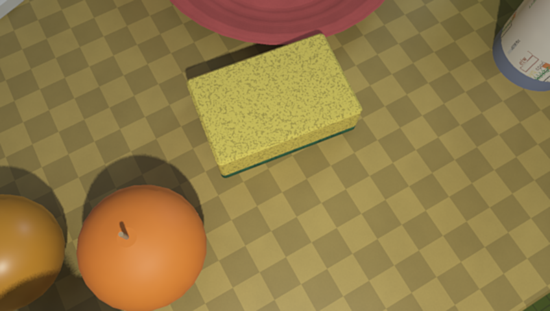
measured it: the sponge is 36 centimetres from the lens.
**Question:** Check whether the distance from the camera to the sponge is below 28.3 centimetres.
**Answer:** No.

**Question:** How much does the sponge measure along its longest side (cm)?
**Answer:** 12.2 centimetres.

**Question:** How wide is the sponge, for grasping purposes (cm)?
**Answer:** 8.5 centimetres.

